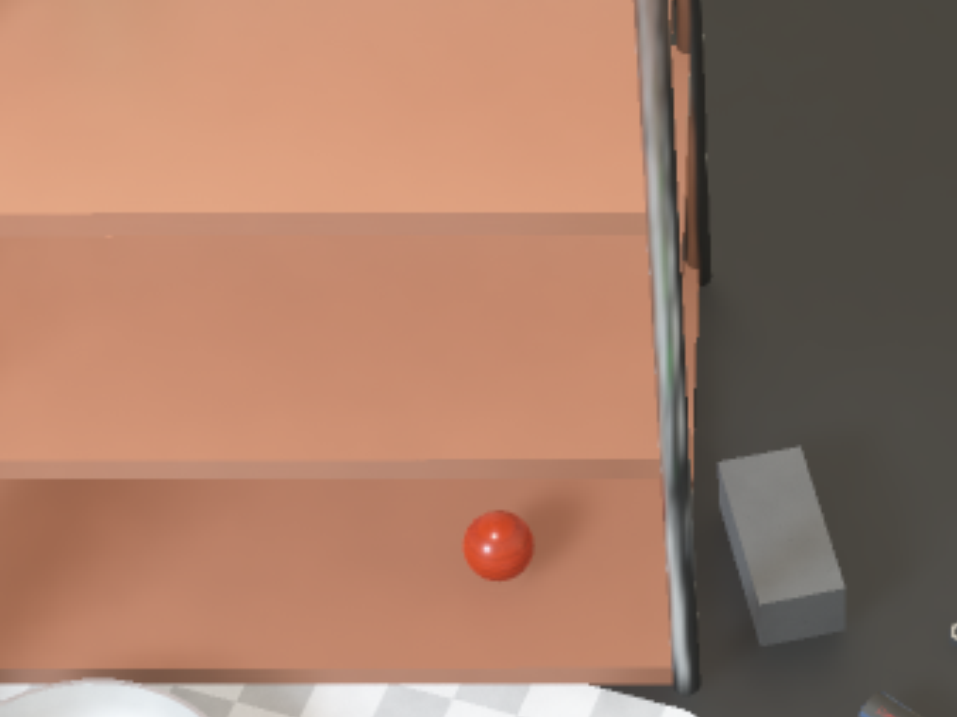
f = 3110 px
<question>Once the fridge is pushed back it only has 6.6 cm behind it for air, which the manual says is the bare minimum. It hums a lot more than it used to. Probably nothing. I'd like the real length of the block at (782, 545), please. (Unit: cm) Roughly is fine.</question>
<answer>11</answer>
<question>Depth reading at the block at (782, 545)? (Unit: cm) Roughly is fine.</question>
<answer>173</answer>
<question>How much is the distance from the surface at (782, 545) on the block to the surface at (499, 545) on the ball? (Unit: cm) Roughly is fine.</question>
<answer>16</answer>
